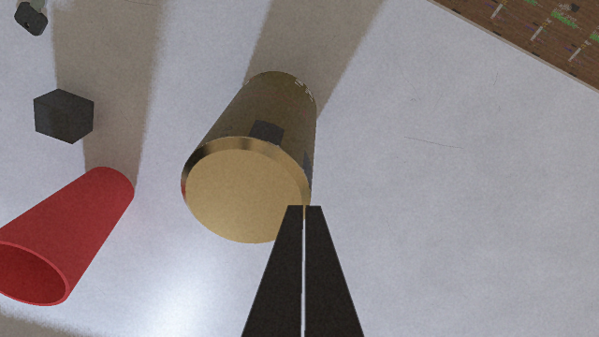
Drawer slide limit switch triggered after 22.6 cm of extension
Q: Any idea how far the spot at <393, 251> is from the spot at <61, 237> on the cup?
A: 29.2 cm
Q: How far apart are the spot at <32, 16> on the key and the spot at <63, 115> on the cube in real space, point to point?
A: 7.3 cm
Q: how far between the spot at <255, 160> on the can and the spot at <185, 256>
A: 26.5 cm
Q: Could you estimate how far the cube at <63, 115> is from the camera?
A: 24.5 cm
